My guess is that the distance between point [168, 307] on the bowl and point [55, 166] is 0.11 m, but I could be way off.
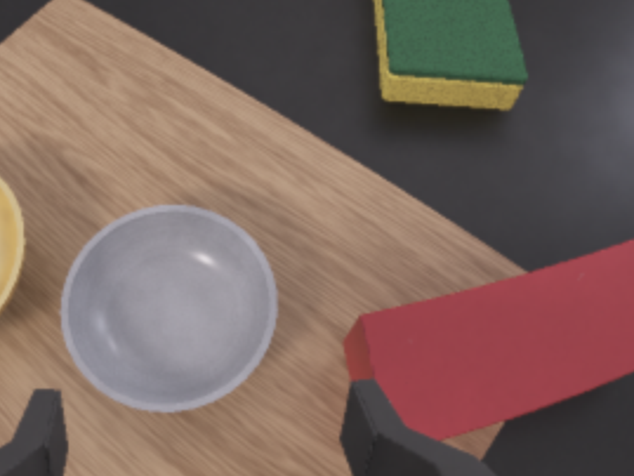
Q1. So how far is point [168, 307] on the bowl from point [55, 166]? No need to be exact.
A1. Around 0.09 m.

